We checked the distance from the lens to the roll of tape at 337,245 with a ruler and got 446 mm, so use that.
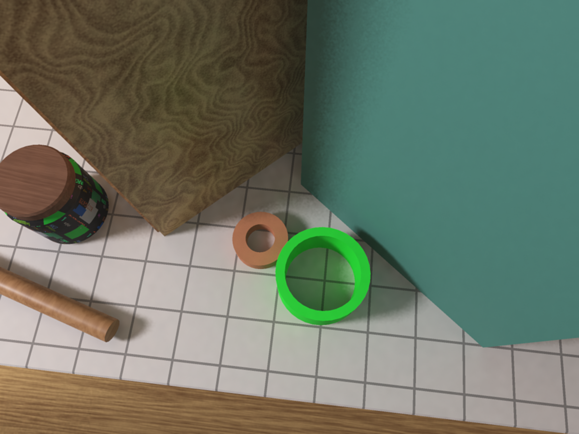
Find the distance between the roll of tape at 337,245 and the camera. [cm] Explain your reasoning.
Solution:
Distance from the camera ≈ 44.6 cm (your figure)
No estimate is needed, so the answer is 44.6 cm.
